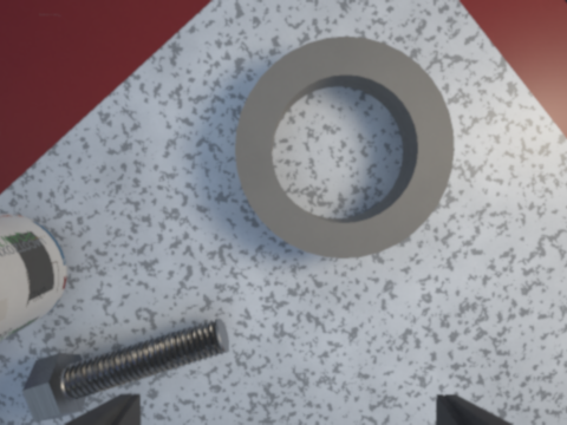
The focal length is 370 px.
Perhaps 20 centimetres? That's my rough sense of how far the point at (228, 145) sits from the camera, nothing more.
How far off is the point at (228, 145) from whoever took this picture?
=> It's 21.3 centimetres away.
